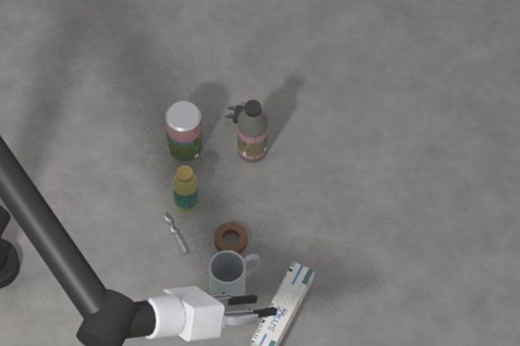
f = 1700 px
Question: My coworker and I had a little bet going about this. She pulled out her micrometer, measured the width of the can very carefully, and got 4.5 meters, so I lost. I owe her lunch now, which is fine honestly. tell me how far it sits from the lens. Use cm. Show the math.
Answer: 4.5 meters can't be right, so I'll go by the picture.
Real span ~ 6.4 cm
Edges: (167, 131), (201, 130)
Span in pixels = sqrt((201 - 167)**2 + (131 - 130)**2) = 34 px
Distance from the camera = focal length * real span / span in pixels = 1700 * 6.4 / 34 = 320.0 cm
